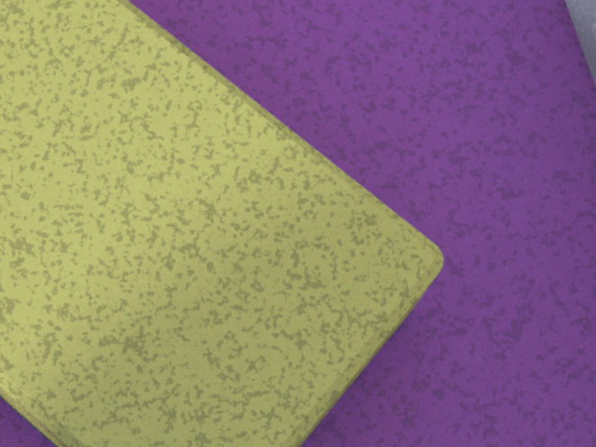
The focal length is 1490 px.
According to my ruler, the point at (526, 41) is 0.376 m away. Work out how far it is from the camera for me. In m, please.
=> 0.376 m.
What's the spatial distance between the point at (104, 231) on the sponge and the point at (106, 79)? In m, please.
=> About 0.034 m.
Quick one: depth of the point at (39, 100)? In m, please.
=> About 0.315 m.
